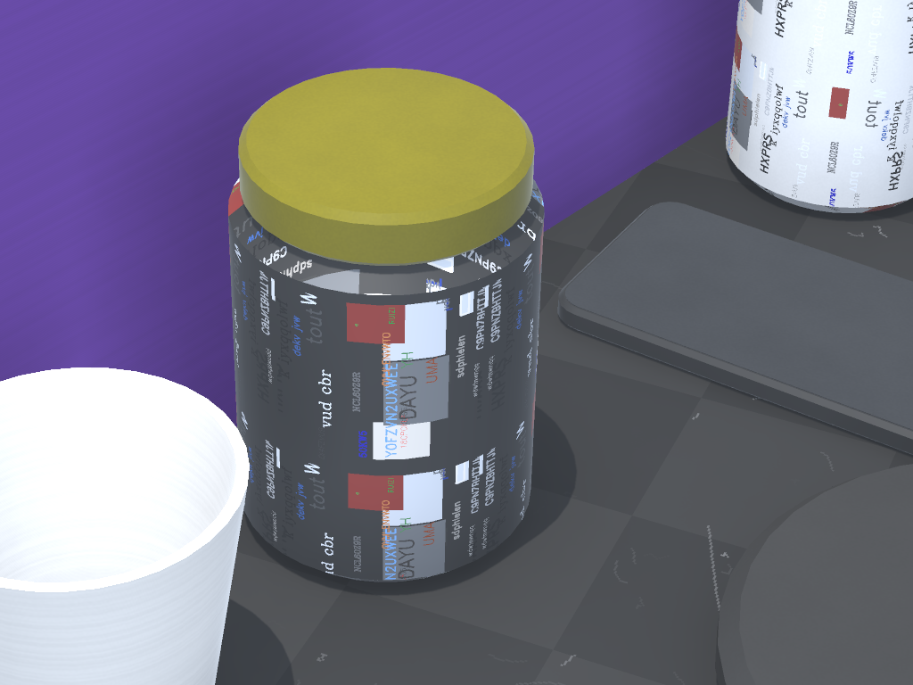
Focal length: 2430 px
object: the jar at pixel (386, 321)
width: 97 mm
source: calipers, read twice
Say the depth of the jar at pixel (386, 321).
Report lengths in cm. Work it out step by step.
True size = 9.7 cm, as given
Opposite edges: (233, 325), (538, 325)
Apparent size = 538 − 233 = 305 px
Depth = focal length × true size / apparent size = 2430 × 9.7 / 305 = 77.3 cm
